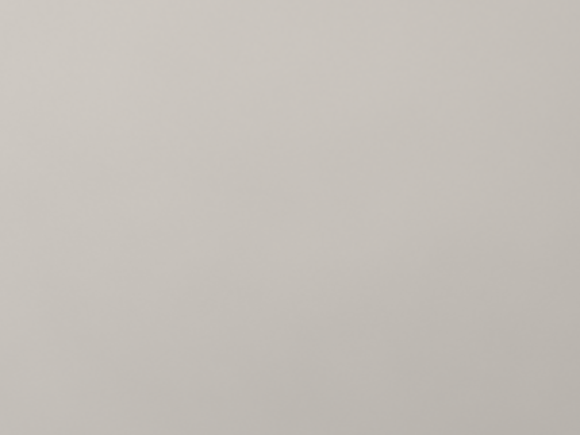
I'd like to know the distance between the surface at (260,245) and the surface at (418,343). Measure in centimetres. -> 3.9 cm
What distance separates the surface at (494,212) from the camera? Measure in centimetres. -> 13.4 cm
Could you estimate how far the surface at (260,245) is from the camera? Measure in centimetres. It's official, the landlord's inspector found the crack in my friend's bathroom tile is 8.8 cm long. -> 13.8 cm
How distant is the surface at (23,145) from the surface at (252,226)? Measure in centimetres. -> 4.3 cm
